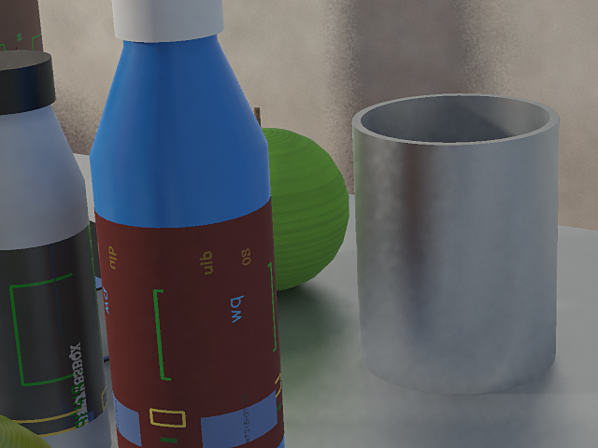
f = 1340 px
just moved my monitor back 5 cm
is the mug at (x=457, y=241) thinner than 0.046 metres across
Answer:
No.
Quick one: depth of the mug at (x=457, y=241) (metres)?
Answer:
About 0.442 metres.
